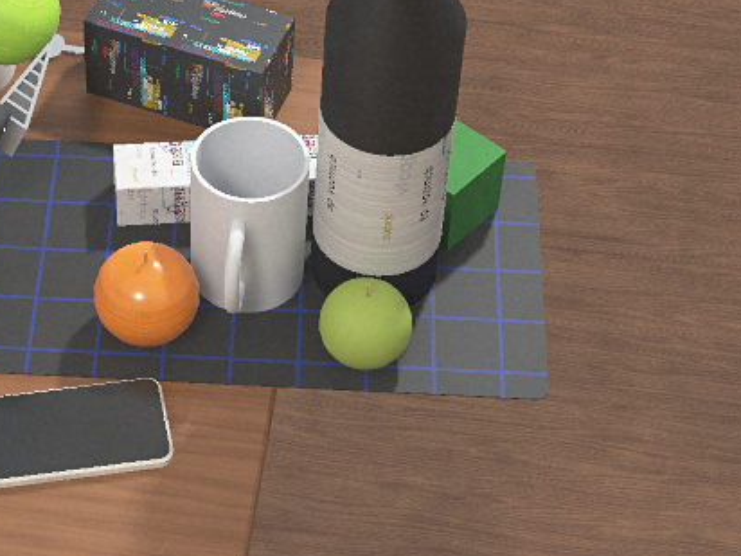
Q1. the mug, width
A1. 0.08m

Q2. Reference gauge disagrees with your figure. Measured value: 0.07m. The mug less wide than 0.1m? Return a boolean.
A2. true

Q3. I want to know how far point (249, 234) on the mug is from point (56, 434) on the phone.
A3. 0.17m

